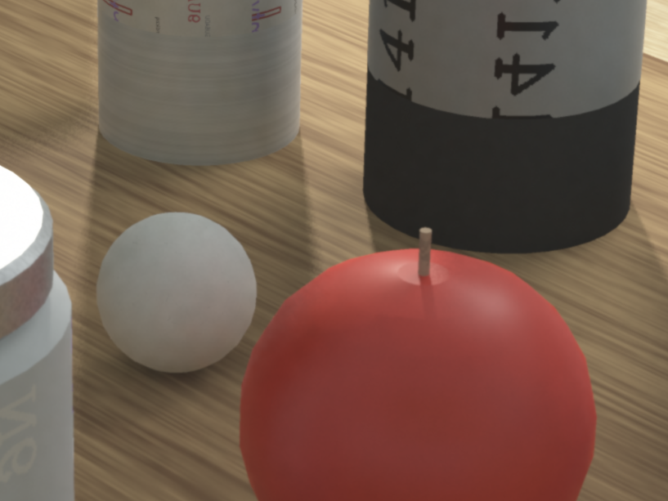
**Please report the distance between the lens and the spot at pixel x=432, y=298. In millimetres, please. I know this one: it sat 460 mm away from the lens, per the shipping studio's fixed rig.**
460

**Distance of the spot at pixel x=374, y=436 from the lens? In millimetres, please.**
450

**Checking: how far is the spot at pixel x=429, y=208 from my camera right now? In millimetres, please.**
598

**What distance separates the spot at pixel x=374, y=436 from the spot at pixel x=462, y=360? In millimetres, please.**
18

